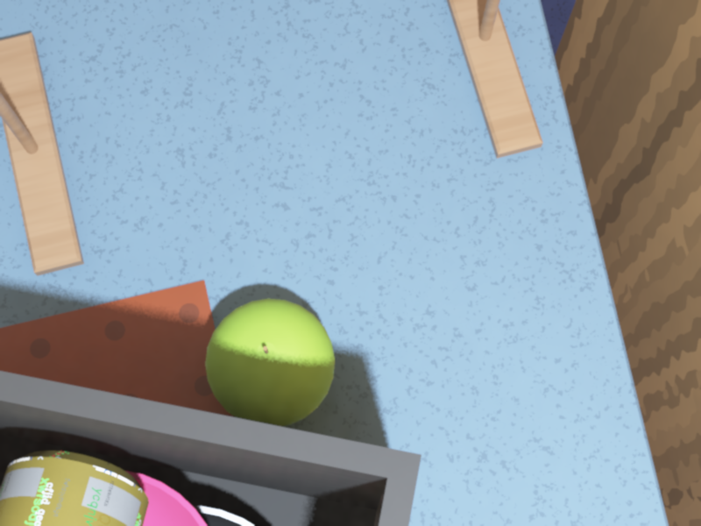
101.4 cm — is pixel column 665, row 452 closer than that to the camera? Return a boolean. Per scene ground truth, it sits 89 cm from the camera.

true

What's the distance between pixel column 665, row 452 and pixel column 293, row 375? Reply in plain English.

It comes to 41.5 cm.

